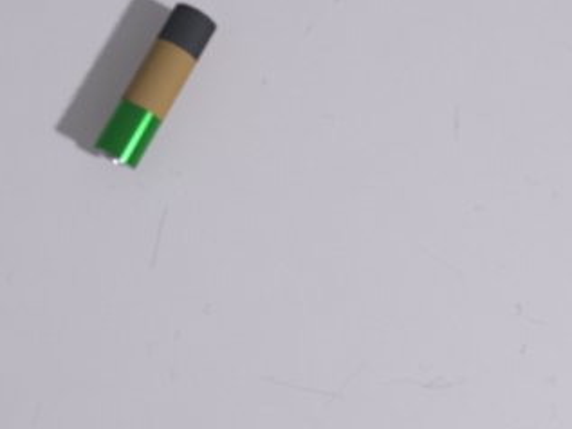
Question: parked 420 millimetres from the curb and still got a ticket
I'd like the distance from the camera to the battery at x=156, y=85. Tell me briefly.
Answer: Somewhere near 222 millimetres.

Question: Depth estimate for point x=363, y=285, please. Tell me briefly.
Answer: 237 millimetres, roughly.

